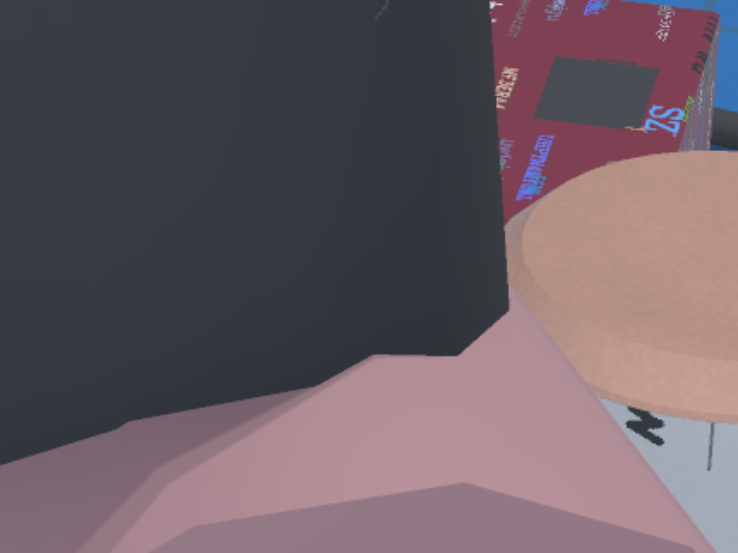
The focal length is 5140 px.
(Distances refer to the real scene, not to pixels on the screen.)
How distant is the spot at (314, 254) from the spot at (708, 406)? Around 6.5 in
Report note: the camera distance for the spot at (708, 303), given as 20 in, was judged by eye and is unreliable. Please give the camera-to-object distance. Around 21 in
